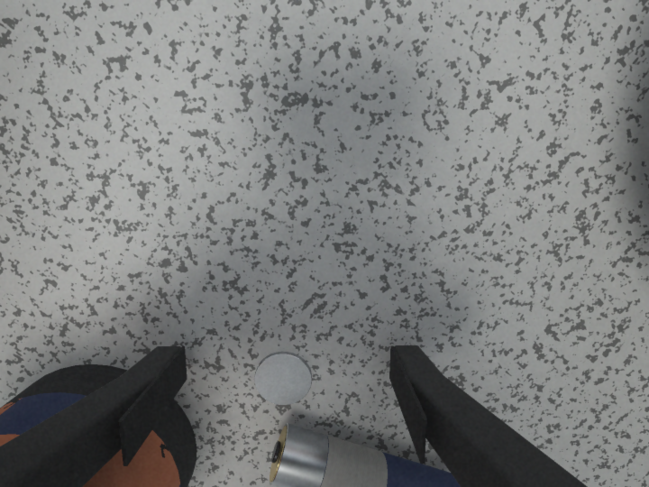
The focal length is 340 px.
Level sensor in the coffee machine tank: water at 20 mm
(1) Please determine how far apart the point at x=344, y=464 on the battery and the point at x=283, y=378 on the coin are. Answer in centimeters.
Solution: About 3.3 cm apart.
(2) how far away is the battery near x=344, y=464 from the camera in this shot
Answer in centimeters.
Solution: 10.9 cm.
